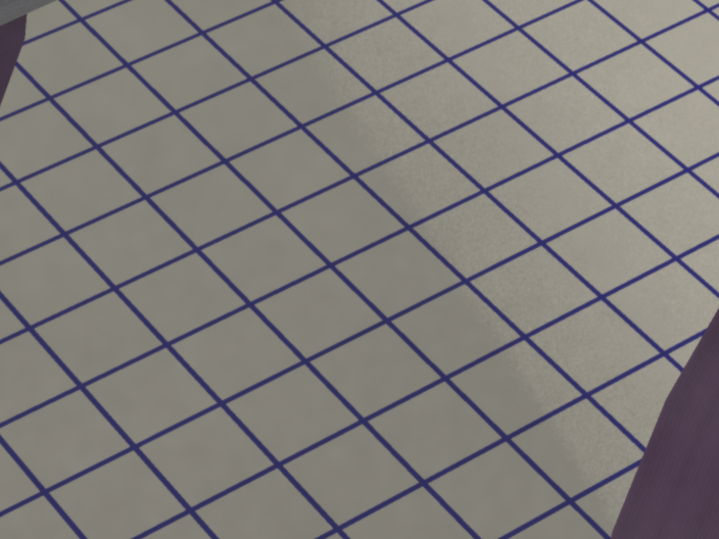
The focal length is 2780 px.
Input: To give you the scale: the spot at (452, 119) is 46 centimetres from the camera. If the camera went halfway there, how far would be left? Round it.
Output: 23 centimetres
